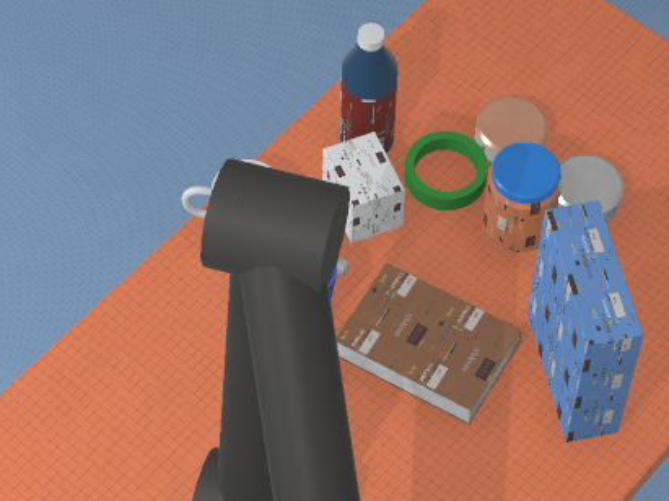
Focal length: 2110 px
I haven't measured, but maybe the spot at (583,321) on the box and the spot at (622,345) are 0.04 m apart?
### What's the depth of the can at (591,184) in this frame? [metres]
About 2.46 m.

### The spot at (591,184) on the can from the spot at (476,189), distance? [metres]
About 0.13 m.

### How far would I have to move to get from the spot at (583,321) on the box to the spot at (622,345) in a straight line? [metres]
About 0.05 m.

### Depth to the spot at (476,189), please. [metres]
About 2.47 m.

